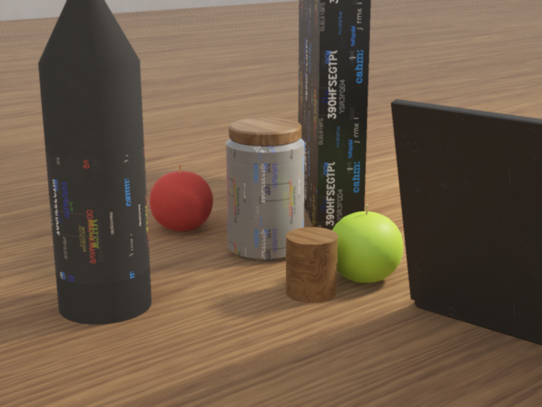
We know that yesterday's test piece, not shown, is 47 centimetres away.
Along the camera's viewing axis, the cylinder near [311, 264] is 82.6 centimetres out.
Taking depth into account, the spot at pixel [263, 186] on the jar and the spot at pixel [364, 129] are 15.2 centimetres apart.
